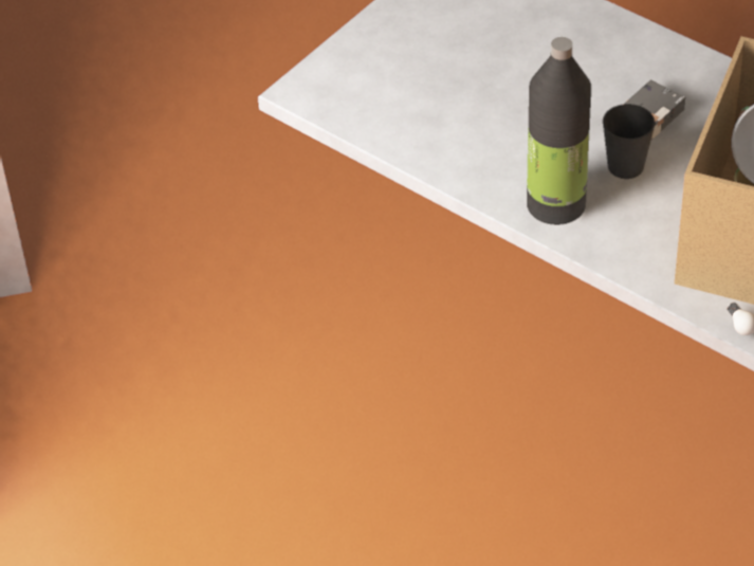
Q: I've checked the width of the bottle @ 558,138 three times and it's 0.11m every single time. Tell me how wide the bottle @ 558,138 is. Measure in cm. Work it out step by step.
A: Actual size = 11.0 cm (from the question)
No estimate is needed, so the answer is 11.0 cm.
